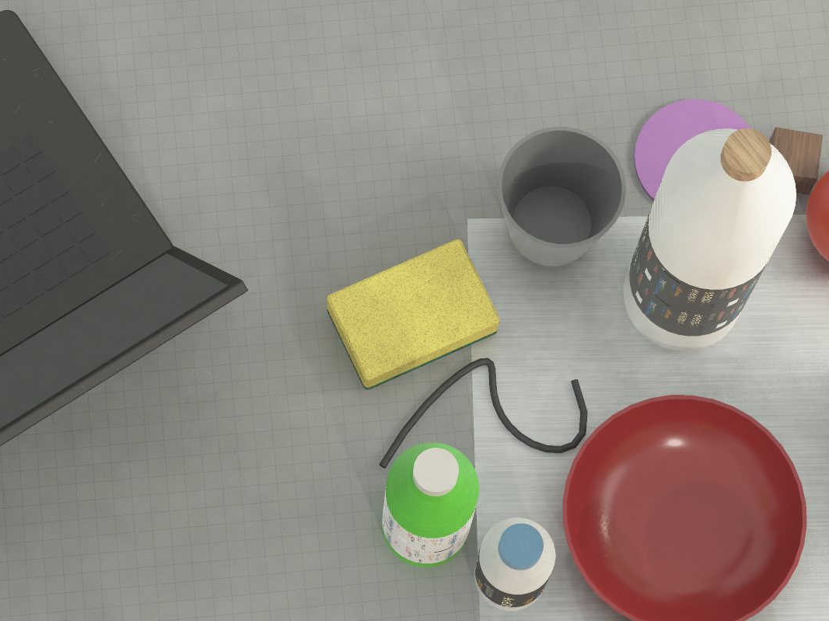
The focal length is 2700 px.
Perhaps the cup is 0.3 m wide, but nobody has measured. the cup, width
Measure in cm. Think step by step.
Depth ≈ 193.5 cm
Edges: (510, 235), (606, 145)
Apparent size = √((606 − 510)² + (235 − 145)²) = 132 px
Physical size = depth × apparent size / focal length = 193.5 × 132 / 2700 = 9.5 cm
